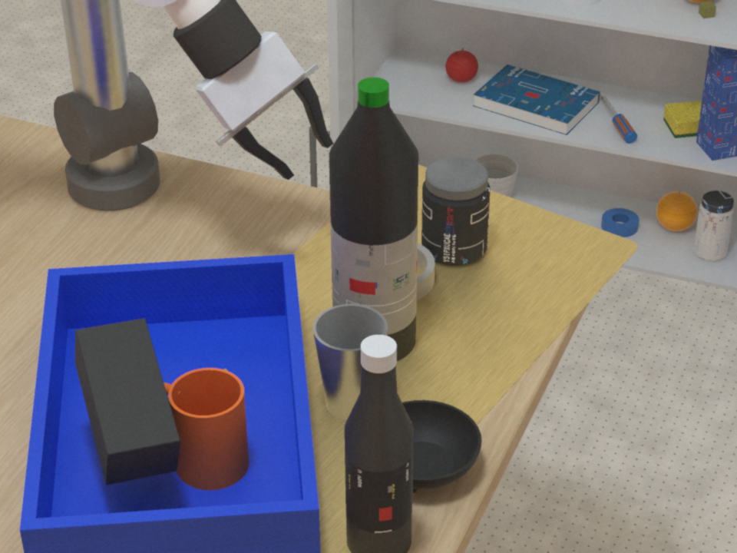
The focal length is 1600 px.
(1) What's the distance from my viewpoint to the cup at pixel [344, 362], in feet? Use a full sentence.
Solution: The camera sees the cup at pixel [344, 362] at a depth of 5.1 feet.
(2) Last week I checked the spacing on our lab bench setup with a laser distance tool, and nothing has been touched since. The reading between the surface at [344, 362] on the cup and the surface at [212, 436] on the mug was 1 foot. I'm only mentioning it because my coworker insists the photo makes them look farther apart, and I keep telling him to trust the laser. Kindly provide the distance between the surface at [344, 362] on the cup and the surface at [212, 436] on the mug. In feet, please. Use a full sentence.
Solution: The segment joining the surface at [344, 362] on the cup and the surface at [212, 436] on the mug has a length of 1 foot.
